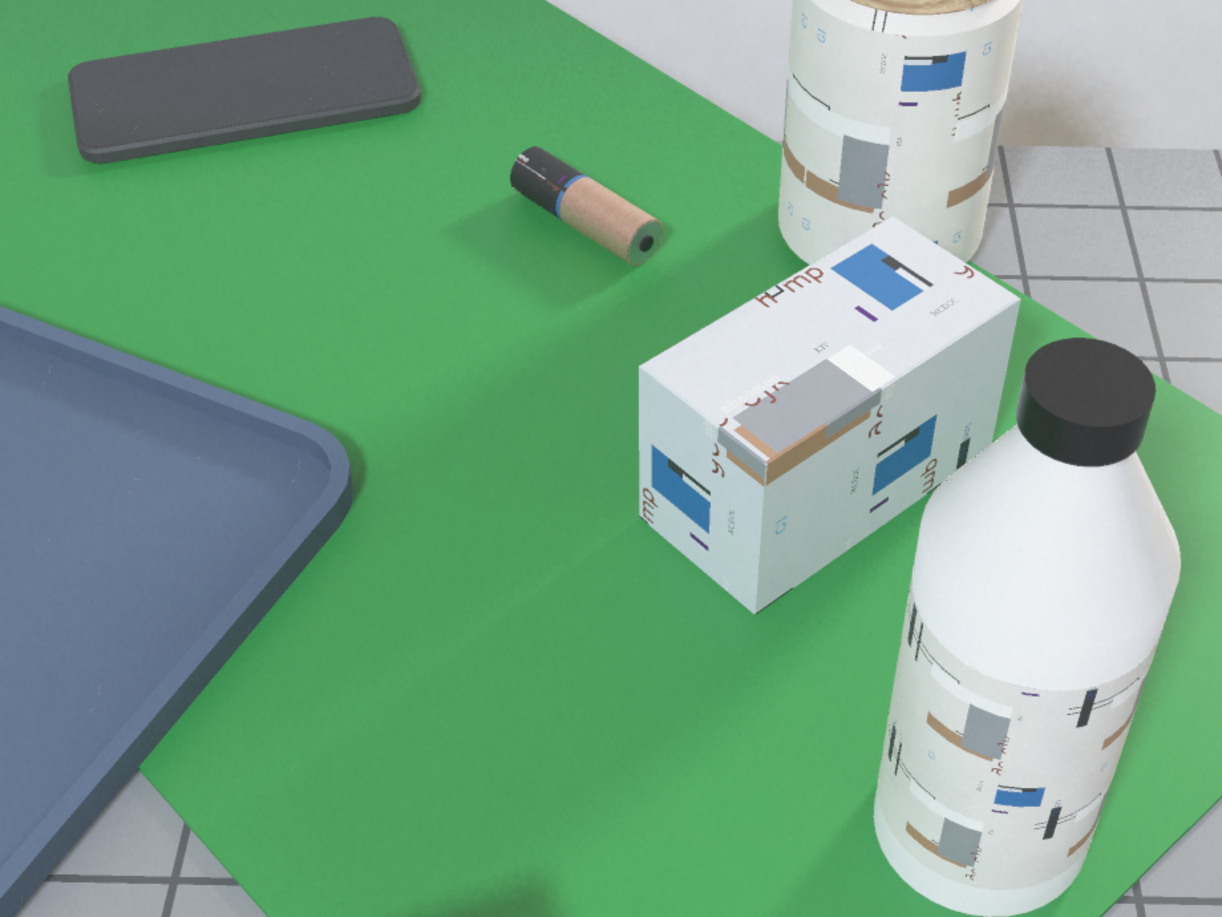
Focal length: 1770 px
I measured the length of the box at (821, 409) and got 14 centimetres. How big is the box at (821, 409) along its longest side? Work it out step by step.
Real size ≈ 14.0 cm, as given
There's nothing to calculate: the length is 14.0 cm.
